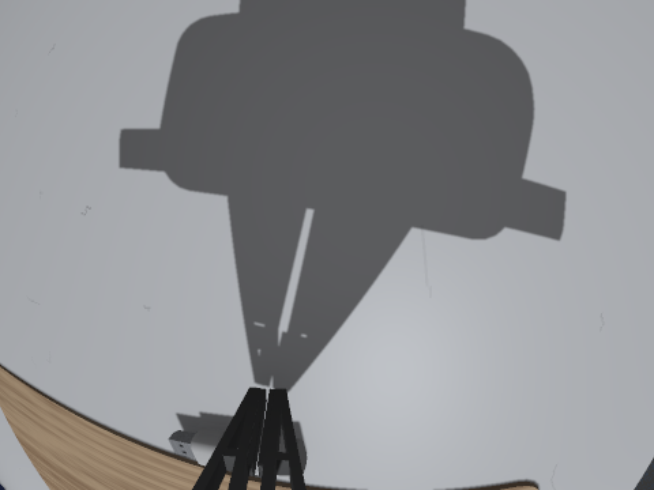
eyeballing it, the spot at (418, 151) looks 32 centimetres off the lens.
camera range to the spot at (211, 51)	7.2 centimetres
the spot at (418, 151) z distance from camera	6.9 centimetres
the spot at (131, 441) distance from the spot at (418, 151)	16.3 centimetres
